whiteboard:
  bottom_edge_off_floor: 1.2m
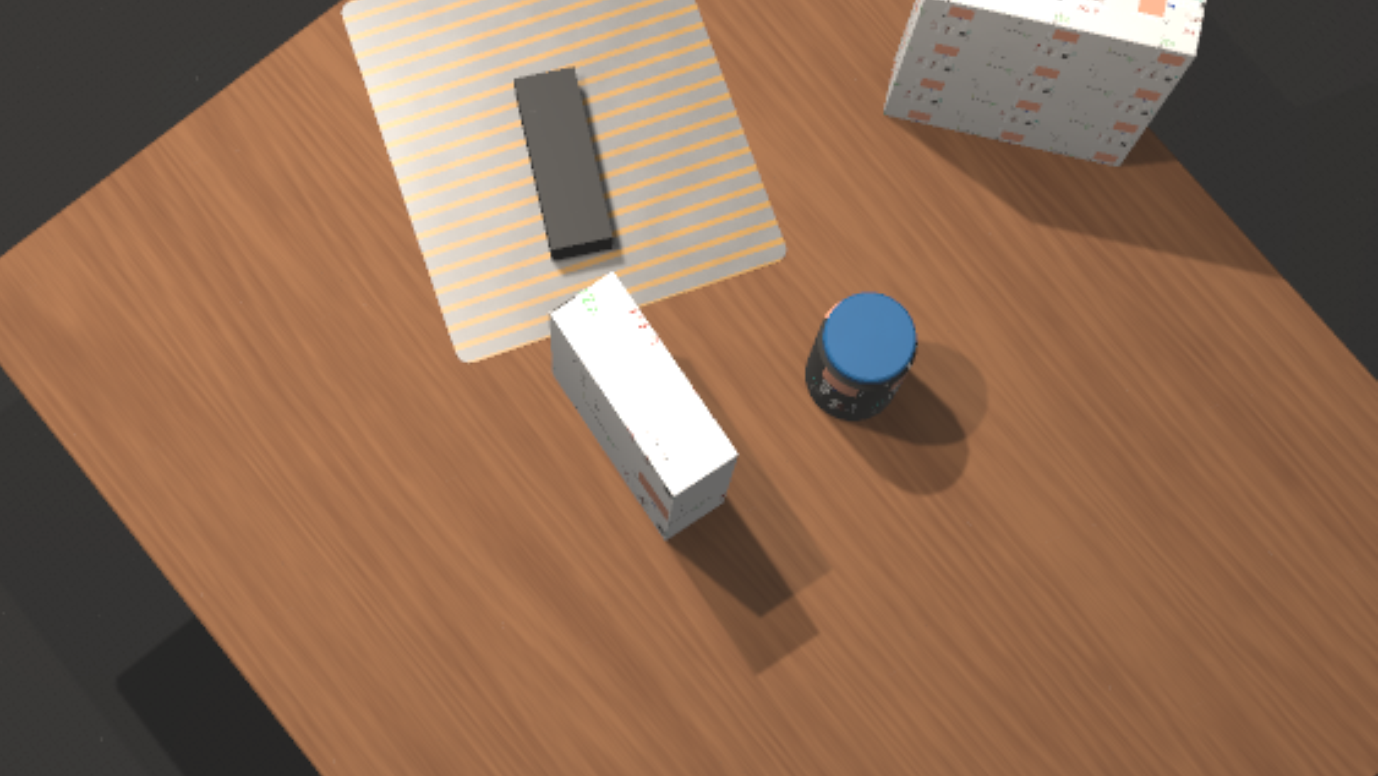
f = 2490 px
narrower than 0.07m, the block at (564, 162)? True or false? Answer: true
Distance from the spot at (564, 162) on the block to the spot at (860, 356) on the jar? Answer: roughly 0.33m
